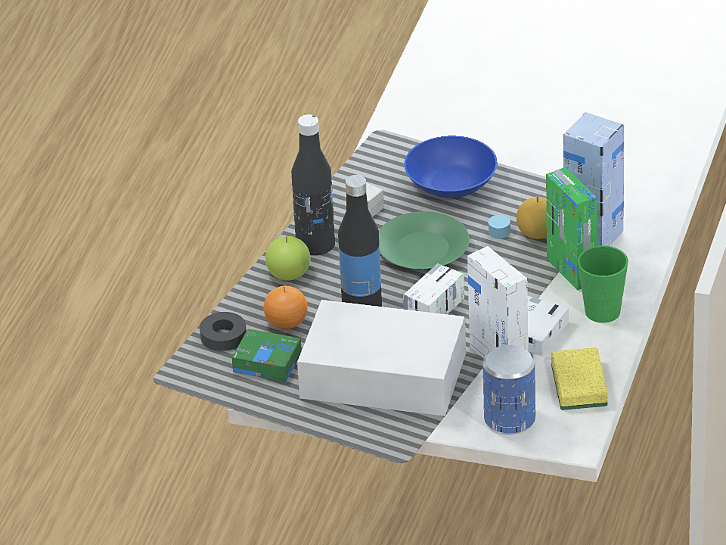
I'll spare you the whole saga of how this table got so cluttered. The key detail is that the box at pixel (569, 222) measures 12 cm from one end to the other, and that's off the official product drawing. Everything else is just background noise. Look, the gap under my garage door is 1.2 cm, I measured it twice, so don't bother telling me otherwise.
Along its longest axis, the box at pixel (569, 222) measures 12 cm.
